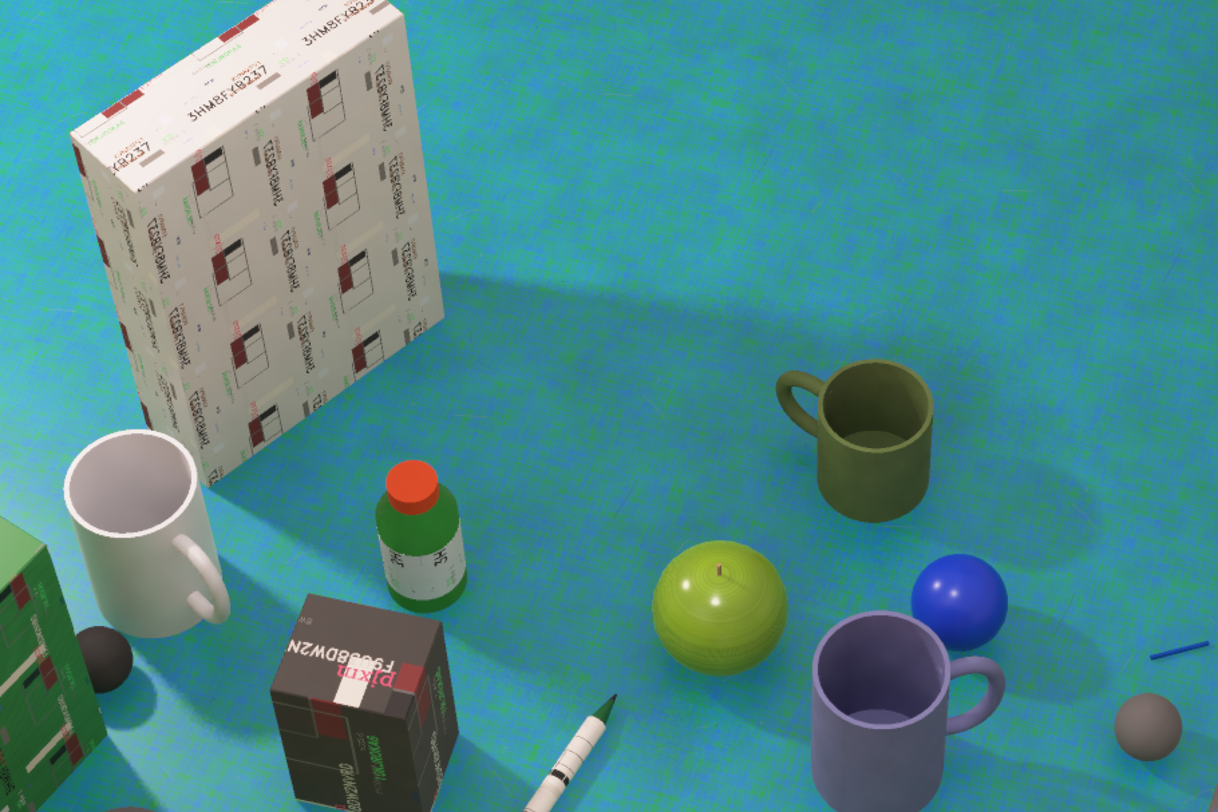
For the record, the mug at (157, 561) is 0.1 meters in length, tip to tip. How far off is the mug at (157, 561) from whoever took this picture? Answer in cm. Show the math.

True size = 10.0 cm (given)
Opposite edges: (117, 433), (168, 635)
Apparent size = √((168 − 117)² + (635 − 433)²) = 208 px
Focal length ≈ 3340 px
Distance = focal length × true size ÷ apparent size = 3340 × 10.0 ÷ 208 = 160.6 cm
